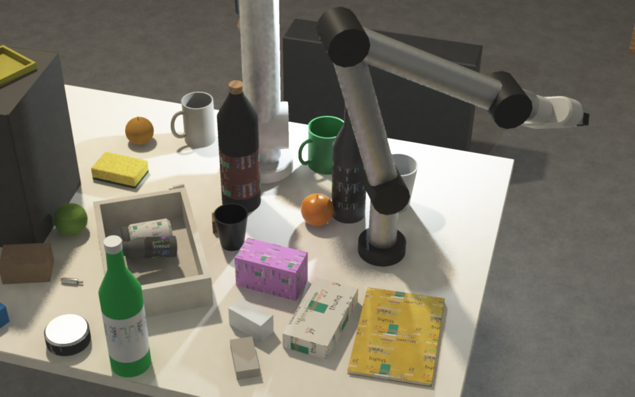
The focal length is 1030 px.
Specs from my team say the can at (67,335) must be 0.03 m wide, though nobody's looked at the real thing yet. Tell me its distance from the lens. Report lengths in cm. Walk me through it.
Actual size: about 8.3 cm
Opposite edges: (45, 339), (89, 330)
Apparent size = sqrt((89 - 45)^2 + (339 - 330)^2) = 45 px
Distance from the camera = focal length * actual size / apparent size = 1030 * 8.3 / 45 = 190.0 cm
